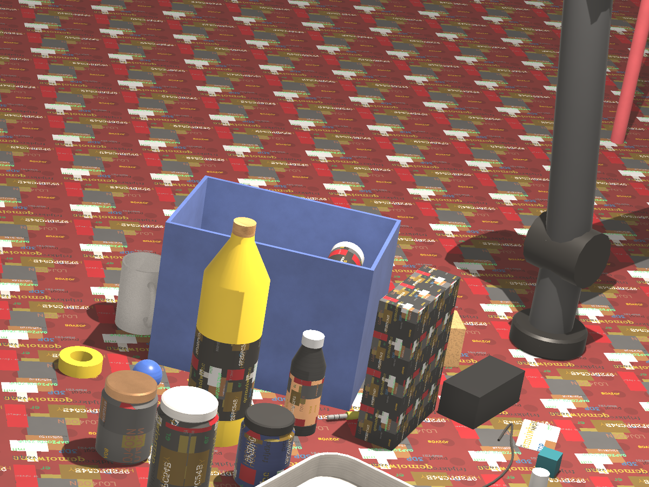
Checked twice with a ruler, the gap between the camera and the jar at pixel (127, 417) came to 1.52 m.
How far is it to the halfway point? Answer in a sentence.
Going by the figure you gave, it's 0.76 m.
